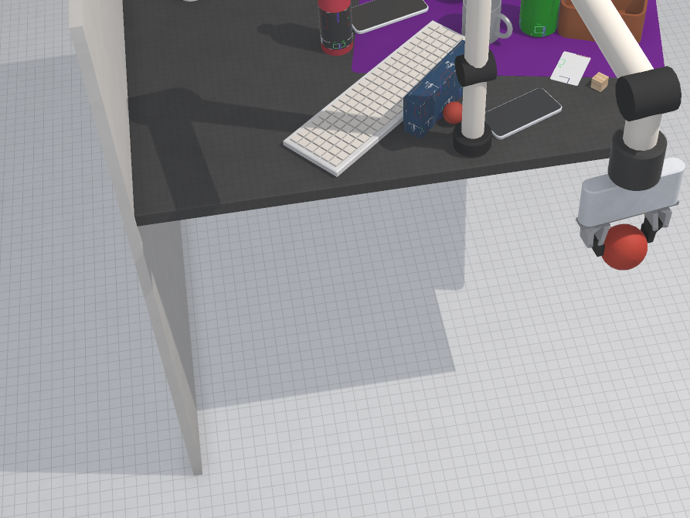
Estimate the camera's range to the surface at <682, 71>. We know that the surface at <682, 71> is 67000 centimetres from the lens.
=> 67000 centimetres can't be right. It looks like about 356 centimetres.
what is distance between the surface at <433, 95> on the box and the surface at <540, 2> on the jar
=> 32 centimetres
